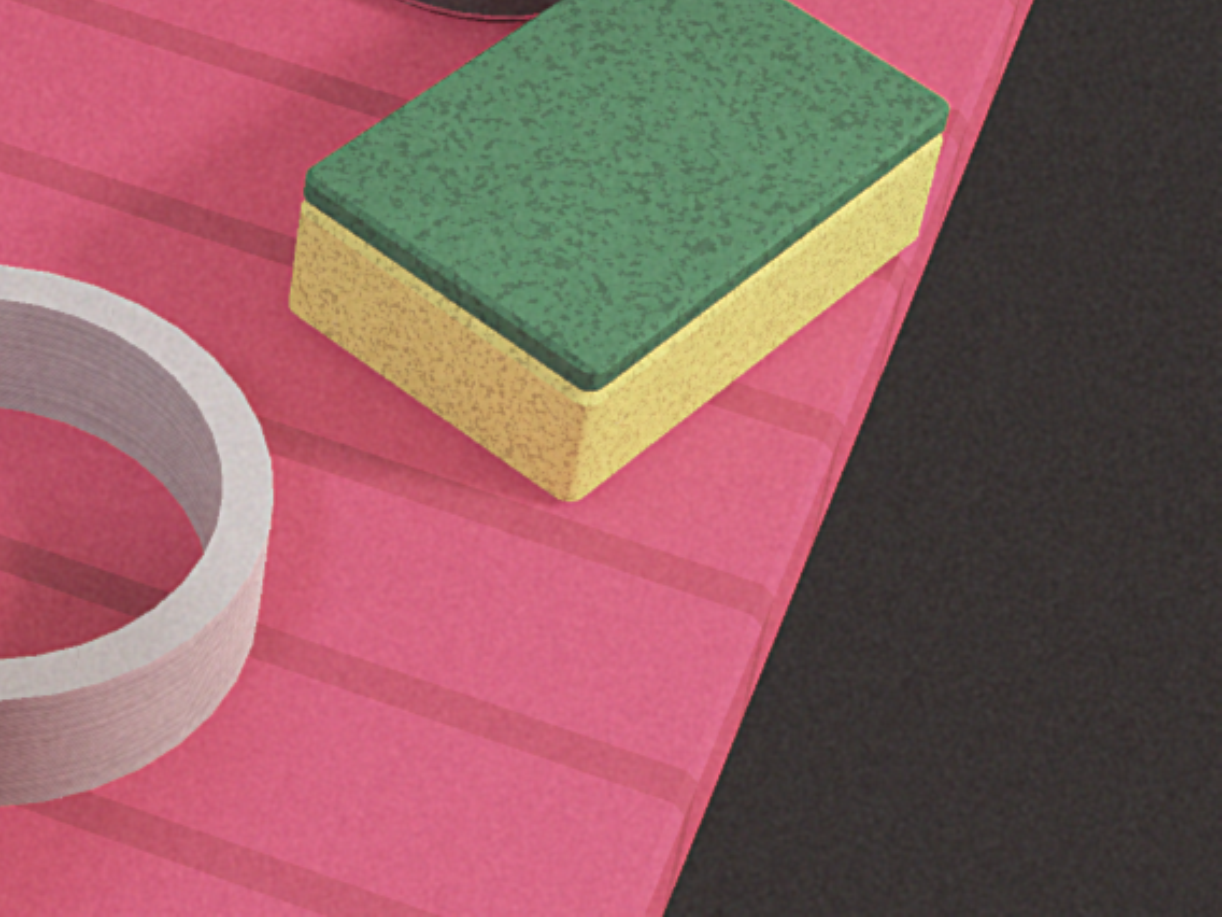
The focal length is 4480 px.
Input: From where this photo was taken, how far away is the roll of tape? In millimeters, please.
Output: 709 mm
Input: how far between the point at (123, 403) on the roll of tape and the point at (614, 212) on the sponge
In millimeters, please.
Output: 85 mm
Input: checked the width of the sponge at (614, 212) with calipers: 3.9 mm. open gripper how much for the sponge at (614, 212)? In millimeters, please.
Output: I think there's been a mix-up: it looks like 68 mm, not 3.9 mm.
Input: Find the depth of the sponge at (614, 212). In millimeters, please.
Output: 722 mm
